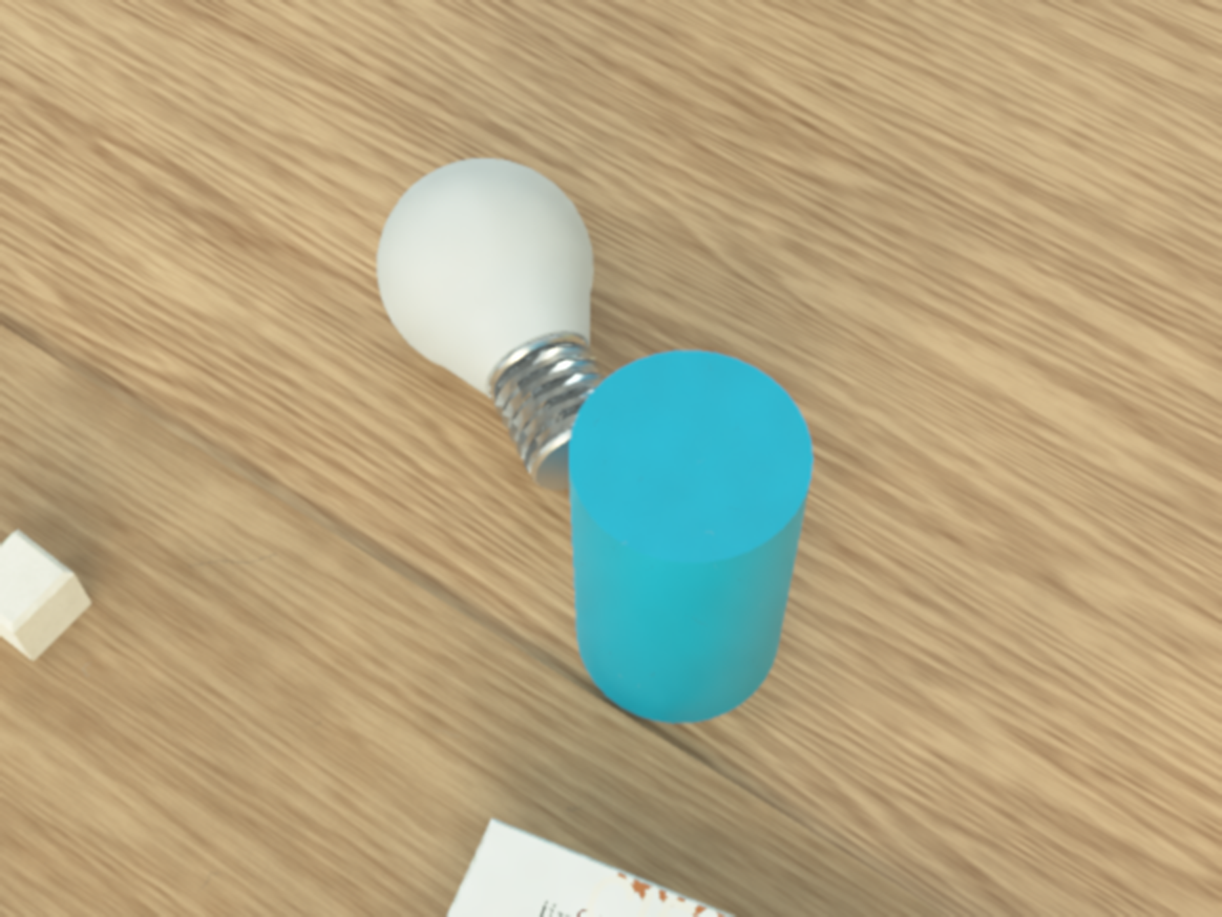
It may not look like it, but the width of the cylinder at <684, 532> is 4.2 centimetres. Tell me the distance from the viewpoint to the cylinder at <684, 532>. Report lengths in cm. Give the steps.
True size = 4.2 cm (as stated)
Edge pixels: (573, 536), (799, 536)
Apparent size = 799 - 573 = 226 px
Focal length ~ 1820 px
Distance = focal length * true size / apparent size = 1820 * 4.2 / 226 = 33.8 cm
